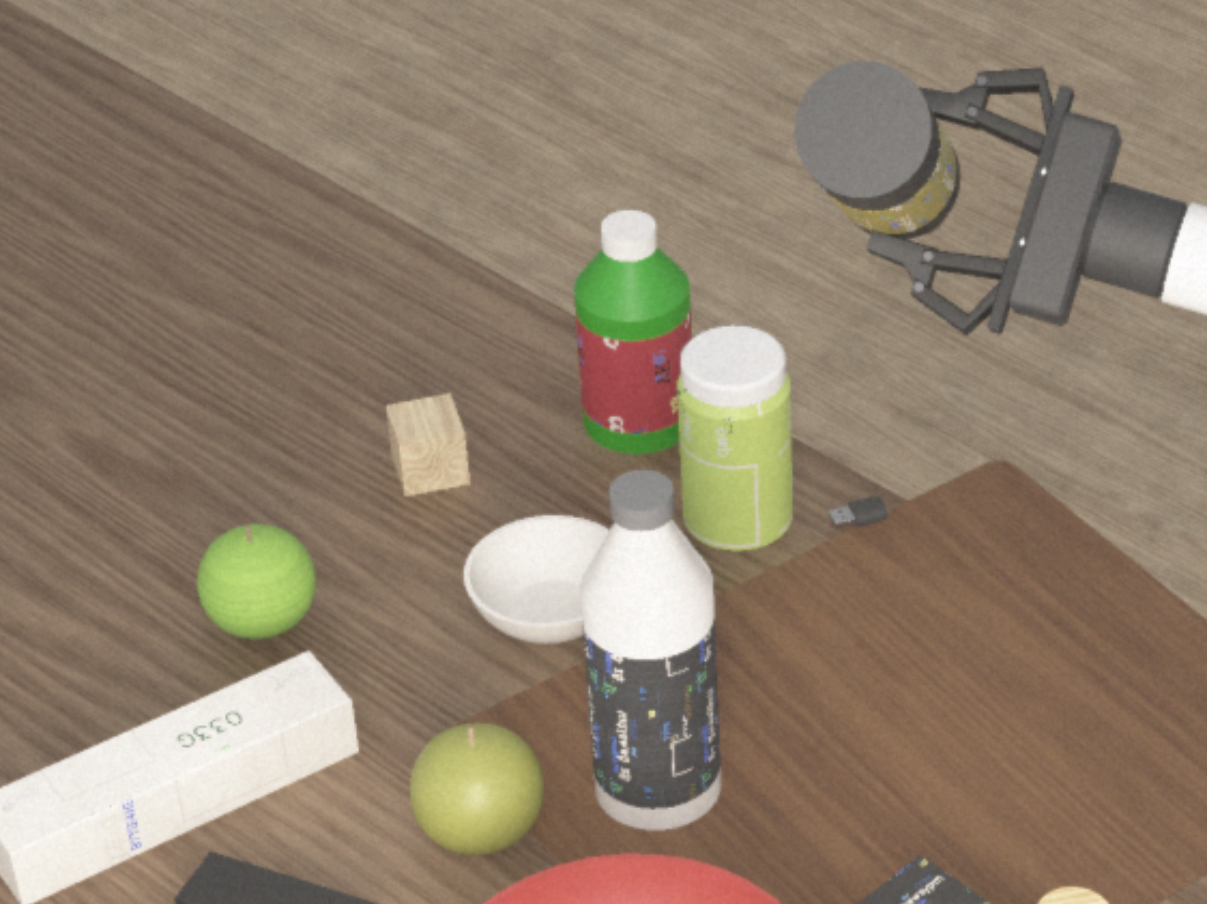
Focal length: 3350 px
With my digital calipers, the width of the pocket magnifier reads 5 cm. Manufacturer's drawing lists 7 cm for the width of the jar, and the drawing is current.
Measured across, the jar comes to 7 cm.
